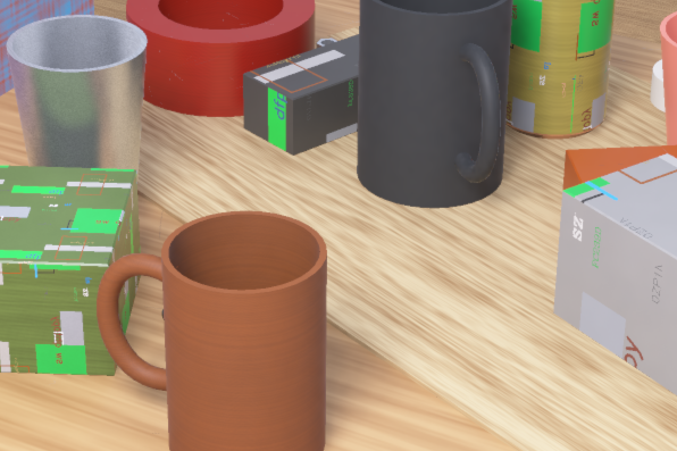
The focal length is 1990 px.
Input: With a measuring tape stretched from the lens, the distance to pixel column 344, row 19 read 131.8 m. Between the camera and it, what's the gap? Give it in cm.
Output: 131.8 m can't be right. It looks like about 131.8cm.
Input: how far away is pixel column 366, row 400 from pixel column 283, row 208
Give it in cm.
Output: Around 18.6cm.
